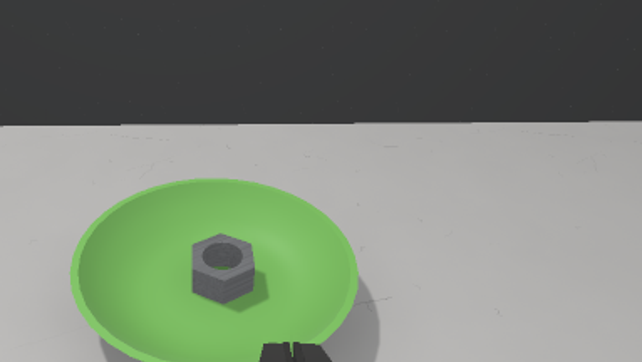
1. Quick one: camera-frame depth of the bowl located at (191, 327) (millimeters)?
199 mm
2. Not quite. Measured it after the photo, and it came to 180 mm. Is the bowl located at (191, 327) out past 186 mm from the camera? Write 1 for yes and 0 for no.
0
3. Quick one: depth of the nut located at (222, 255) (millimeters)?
205 mm
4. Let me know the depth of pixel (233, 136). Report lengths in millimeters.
305 mm
